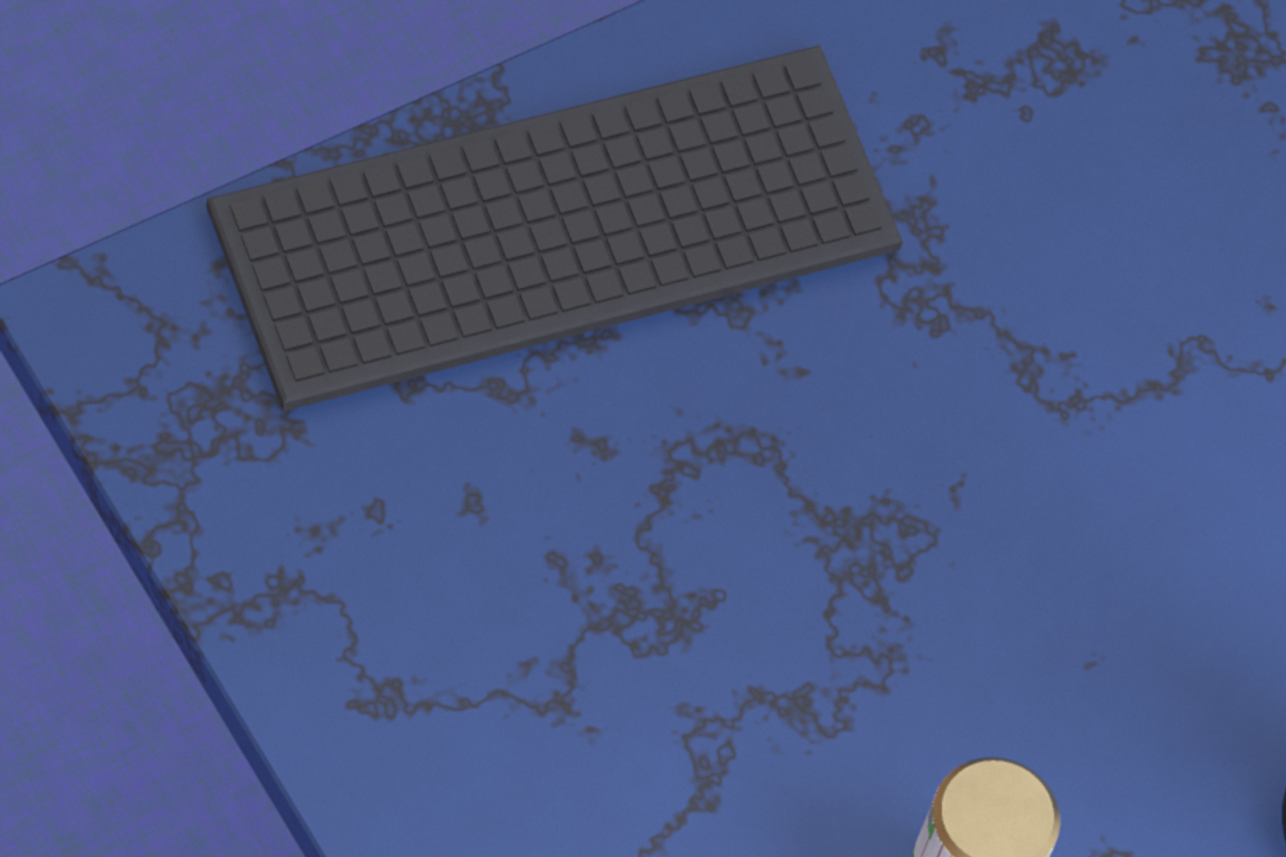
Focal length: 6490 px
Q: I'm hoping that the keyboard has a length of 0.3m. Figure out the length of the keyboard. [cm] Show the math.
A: Distance from the camera: about 353.5 cm
Endpoints: (243, 305), (860, 144)
Apparent span = sqrt((860 - 243)^2 + (305 - 144)^2) = 638 px
Physical span = distance from the camera * apparent span / focal length = 353.5 * 638 / 6490 = 34.8 cm
